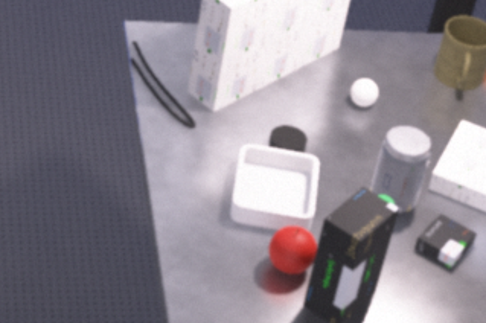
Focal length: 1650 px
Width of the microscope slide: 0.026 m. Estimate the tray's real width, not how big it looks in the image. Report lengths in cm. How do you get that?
Distance from the camera ≈ 242.1 cm
Endpoints: (235, 182), (314, 195)
Apparent size = sqrt((314 - 235)^2 + (195 - 182)^2) = 80 px
Physical size = distance from the camera * apparent size / focal length = 242.1 * 80 / 1650 = 11.7 cm
